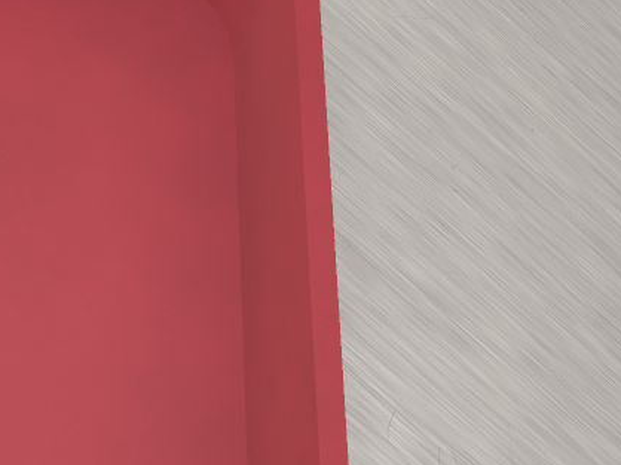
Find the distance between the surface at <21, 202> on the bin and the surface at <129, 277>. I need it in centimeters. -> 3.5 cm.
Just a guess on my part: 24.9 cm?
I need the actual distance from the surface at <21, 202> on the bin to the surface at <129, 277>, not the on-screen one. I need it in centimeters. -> 3.5 cm.
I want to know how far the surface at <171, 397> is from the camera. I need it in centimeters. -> 20 cm.
